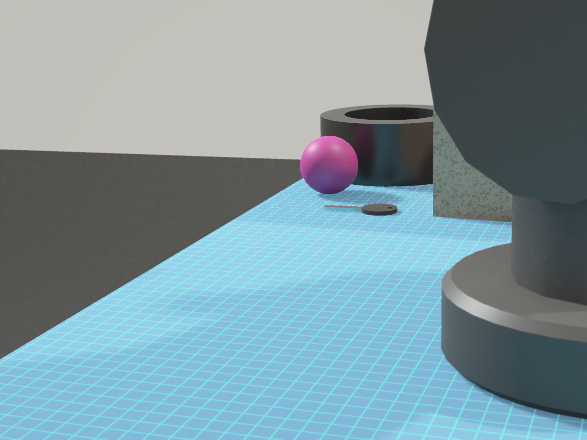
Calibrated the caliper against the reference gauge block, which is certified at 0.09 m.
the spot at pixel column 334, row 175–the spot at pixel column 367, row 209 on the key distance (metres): 0.05
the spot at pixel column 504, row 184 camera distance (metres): 0.38
